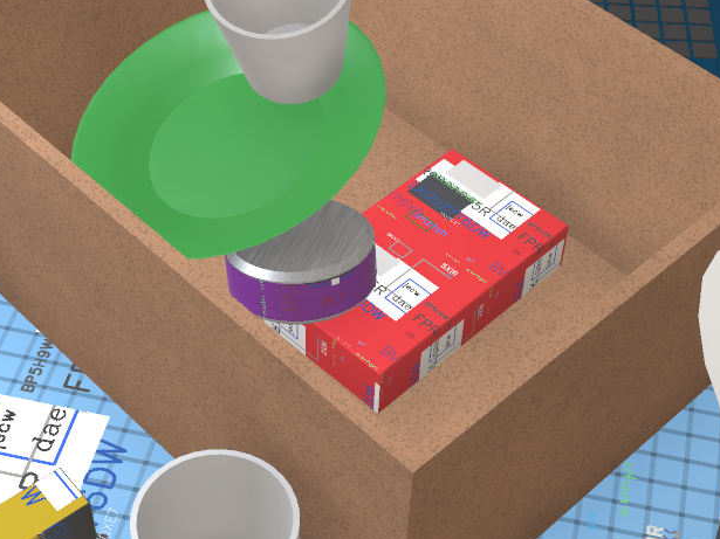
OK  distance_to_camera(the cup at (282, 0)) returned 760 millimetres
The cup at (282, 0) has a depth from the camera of 760 millimetres.
